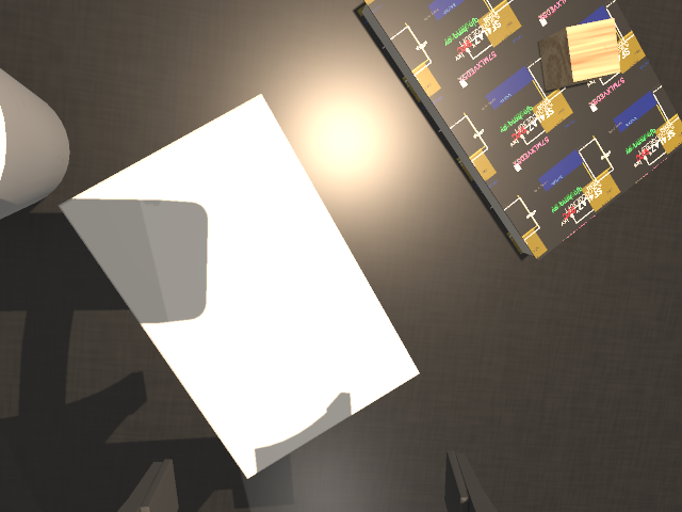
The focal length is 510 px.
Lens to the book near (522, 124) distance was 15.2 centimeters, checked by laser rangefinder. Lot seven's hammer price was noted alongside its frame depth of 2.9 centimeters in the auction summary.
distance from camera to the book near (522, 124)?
15.2 centimeters
